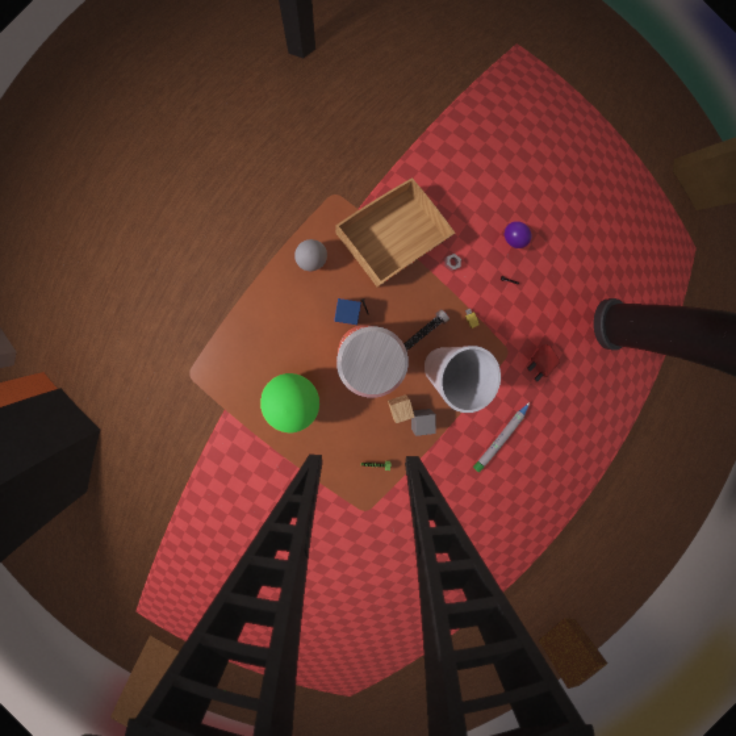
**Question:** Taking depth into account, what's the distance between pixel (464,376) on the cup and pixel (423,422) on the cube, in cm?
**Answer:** 7.9

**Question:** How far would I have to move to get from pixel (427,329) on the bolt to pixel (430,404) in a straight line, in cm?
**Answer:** 10.4

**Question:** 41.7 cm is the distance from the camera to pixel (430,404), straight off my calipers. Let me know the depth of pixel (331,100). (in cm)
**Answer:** 96.4

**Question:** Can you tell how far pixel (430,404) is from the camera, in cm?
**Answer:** 41.7

